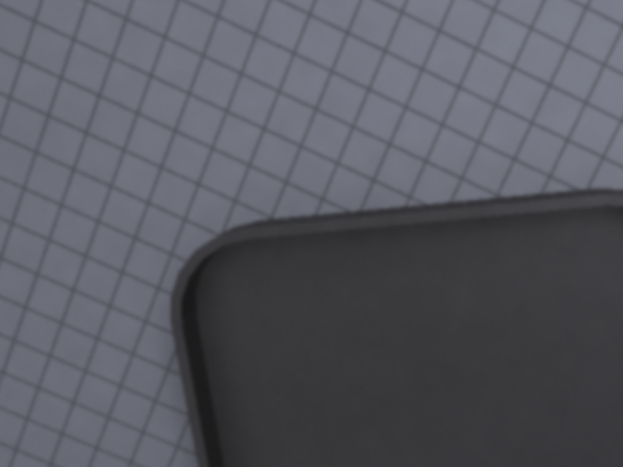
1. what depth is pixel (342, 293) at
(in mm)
203 millimetres
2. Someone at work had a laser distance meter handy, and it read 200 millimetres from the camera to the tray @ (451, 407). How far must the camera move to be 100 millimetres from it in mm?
100 millimetres
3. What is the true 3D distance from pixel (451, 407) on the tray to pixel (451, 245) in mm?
40 millimetres
